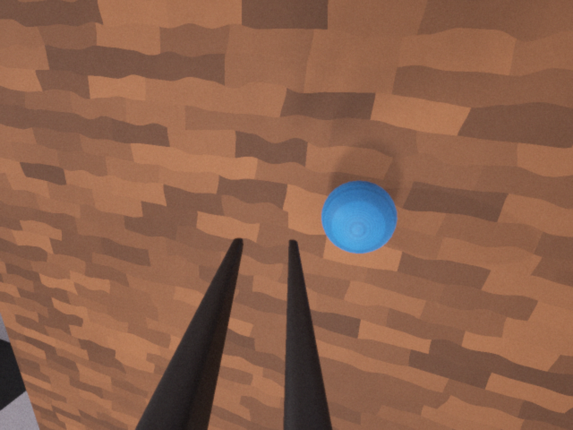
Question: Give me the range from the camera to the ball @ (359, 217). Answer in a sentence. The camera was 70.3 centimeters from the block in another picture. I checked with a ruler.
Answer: It's roughly 13 centimeters from the lens.

